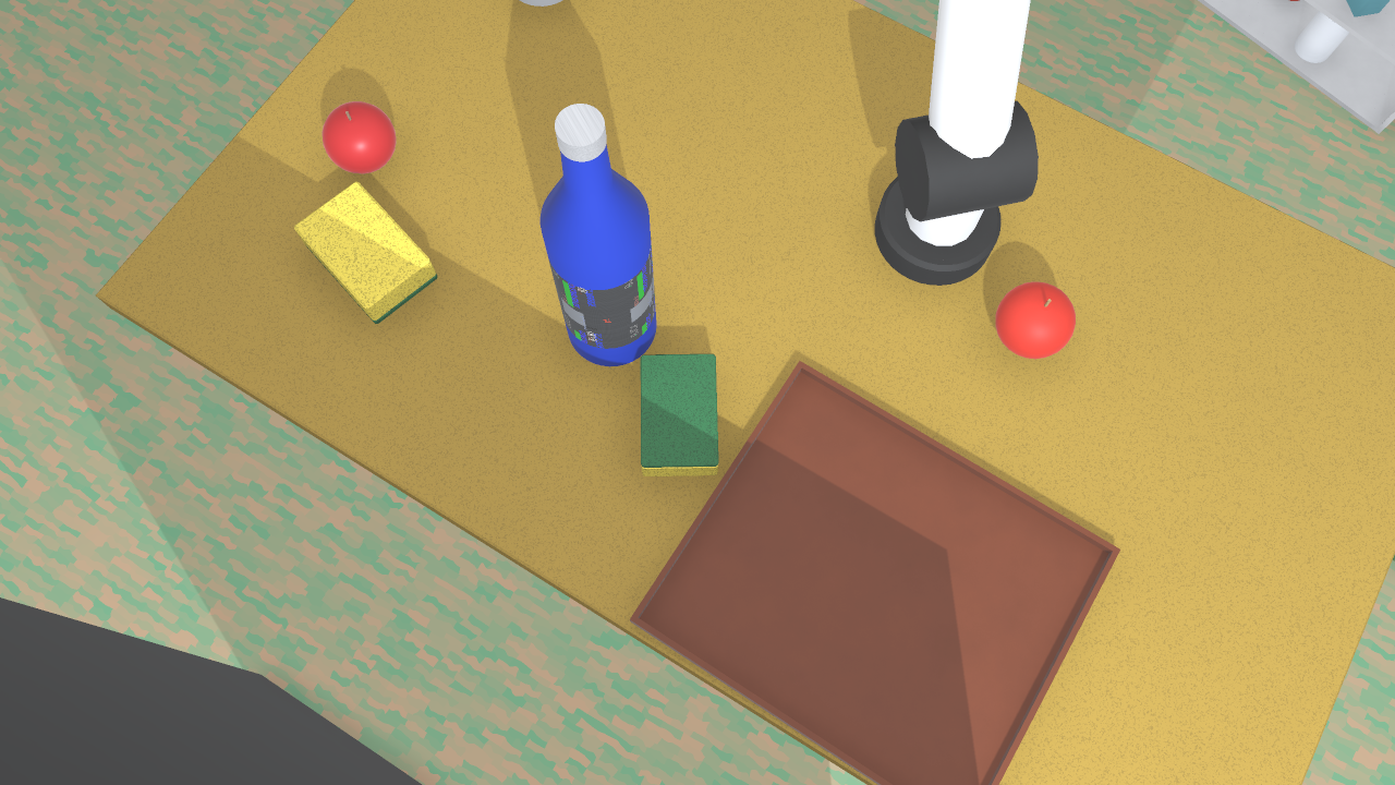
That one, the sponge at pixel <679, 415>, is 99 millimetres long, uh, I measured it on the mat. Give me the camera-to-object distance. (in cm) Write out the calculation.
True span = 9.9 cm (as stated)
Edges: (679, 354), (679, 475)
Span in the image = 475 - 354 = 121 px
Focal length ≈ 1120 px
Depth = focal length * true span / span in the image = 1120 * 9.9 / 121 = 91.6 cm
